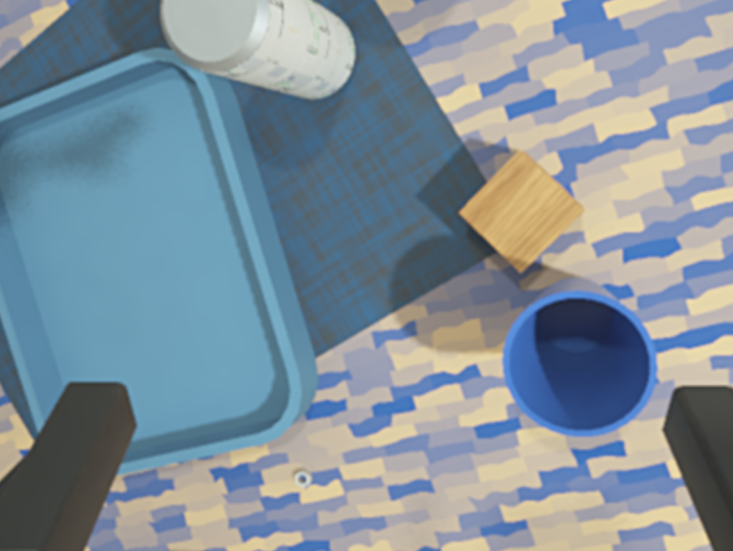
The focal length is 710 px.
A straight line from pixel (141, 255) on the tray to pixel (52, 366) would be 0.109 m long.
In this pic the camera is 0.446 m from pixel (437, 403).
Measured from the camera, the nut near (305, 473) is 0.474 m away.
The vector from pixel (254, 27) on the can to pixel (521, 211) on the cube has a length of 0.163 m.
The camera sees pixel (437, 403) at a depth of 0.446 m.
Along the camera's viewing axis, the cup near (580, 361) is 0.399 m out.
